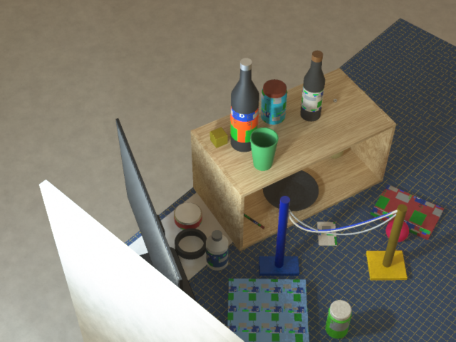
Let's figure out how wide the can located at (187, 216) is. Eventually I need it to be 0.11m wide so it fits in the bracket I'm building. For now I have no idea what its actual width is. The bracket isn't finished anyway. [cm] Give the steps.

Depth ≈ 232.4 cm
Endpoints: (174, 216), (201, 216)
Size in the image = 201 - 174 = 27 px
Focal length ≈ 780 px
Physical size = depth · size in the image / focal length = 232.4 · 27 / 780 = 8.0 cm
